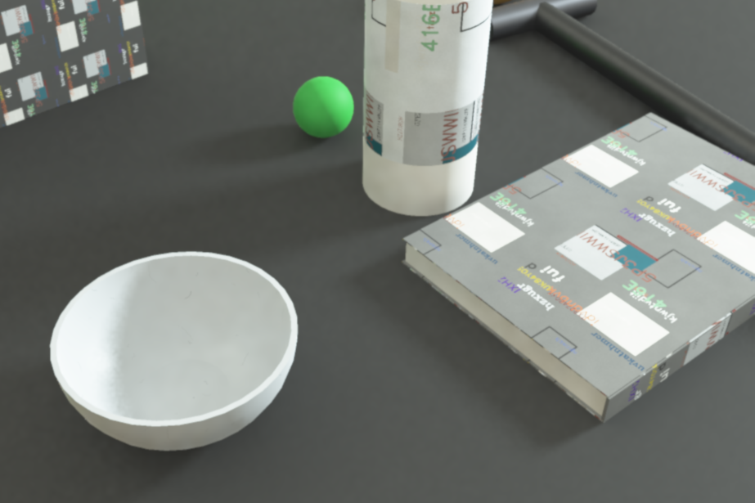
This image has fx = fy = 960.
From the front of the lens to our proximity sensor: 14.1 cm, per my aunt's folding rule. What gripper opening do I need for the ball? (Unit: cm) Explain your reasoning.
Depth ≈ 68.4 cm
Opposite edges: (293, 107), (352, 107)
Size in pixels = 352 - 293 = 59 px
True size = depth × size in pixels / focal length = 68.4 × 59 / 960 = 4.2 cm
